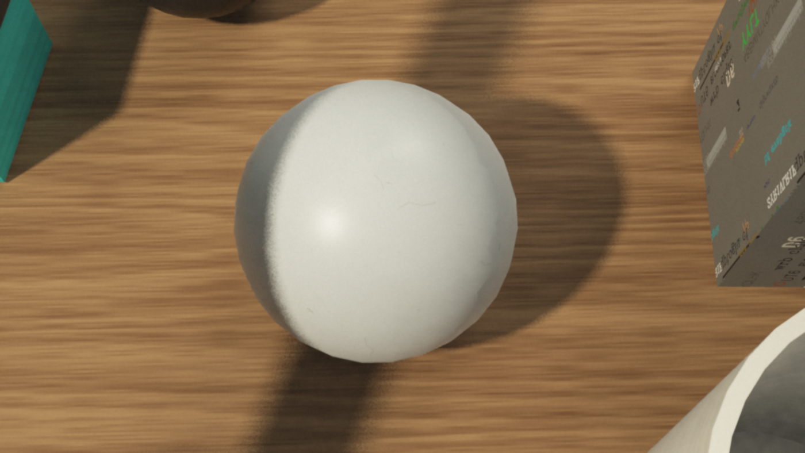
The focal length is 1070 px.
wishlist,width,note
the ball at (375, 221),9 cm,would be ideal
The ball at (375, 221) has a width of 6 cm.
